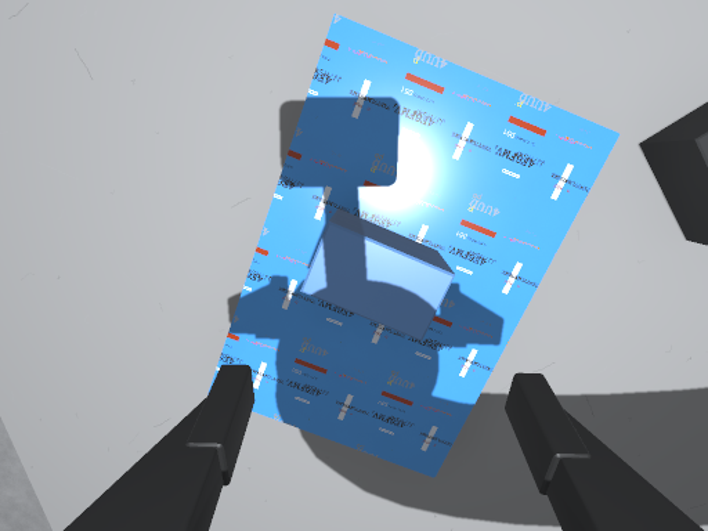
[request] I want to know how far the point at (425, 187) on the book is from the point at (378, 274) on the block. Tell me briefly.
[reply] Around 69 millimeters.
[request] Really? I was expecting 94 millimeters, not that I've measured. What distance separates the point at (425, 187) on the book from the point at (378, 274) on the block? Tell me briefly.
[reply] Roughly 69 millimeters.
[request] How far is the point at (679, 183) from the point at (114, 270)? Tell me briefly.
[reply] About 339 millimeters, straight-line.
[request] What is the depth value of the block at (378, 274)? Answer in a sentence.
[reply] It's 176 millimeters away.
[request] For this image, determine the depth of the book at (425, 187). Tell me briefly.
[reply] 218 millimeters, roughly.
